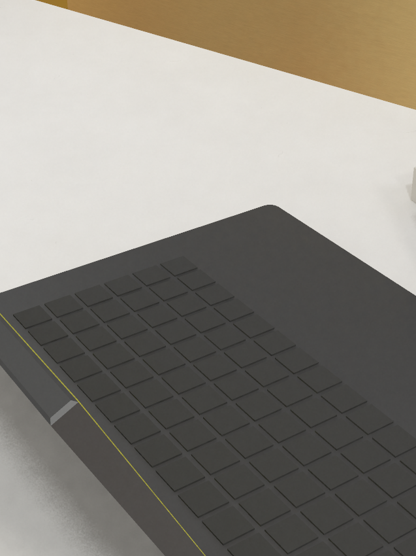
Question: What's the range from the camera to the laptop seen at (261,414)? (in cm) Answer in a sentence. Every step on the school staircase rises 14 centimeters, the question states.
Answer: The laptop seen at (261,414) sits 50.3 centimeters from the camera.

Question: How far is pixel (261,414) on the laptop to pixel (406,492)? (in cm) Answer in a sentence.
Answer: The Euclidean distance from pixel (261,414) on the laptop to pixel (406,492) measures 8.1 centimeters.

